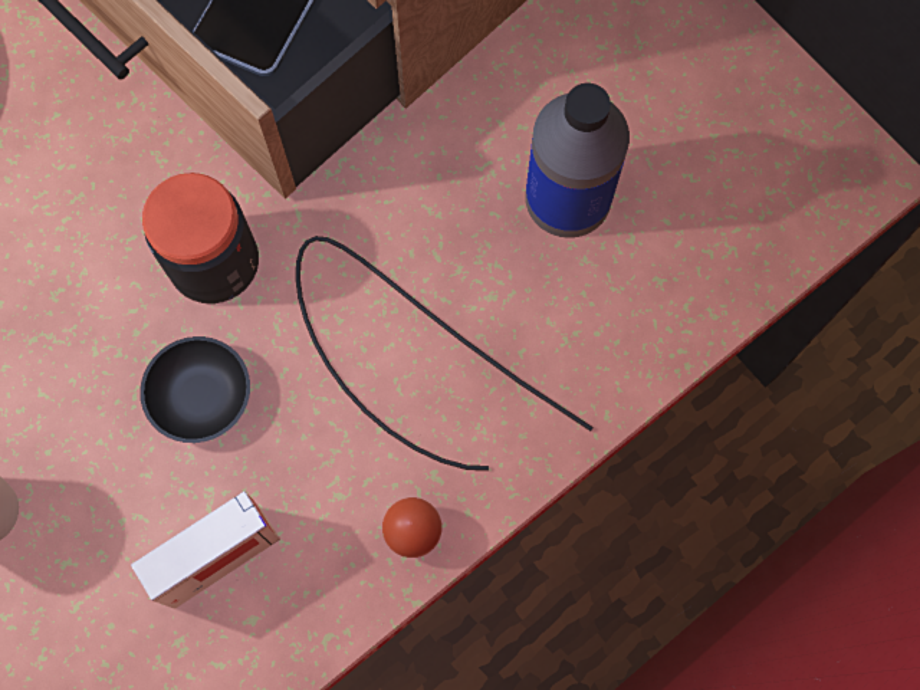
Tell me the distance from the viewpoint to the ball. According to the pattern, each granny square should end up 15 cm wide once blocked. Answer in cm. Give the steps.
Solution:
Physical span ≈ 4.0 cm
Opposite edges: (383, 527), (440, 527)
Span in pixels = 440 - 383 = 57 px
Focal length ≈ 1250 px
Distance from the camera = focal length * physical span / span in pixels = 1250 * 4.0 / 57 = 87.7 cm
